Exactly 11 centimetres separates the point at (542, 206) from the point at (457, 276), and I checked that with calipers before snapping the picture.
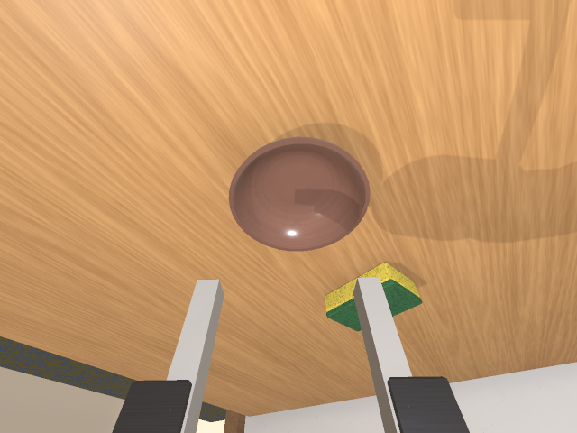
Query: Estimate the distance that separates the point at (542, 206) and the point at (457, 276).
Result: 11 centimetres
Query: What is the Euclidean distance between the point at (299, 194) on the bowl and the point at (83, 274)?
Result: 27 centimetres
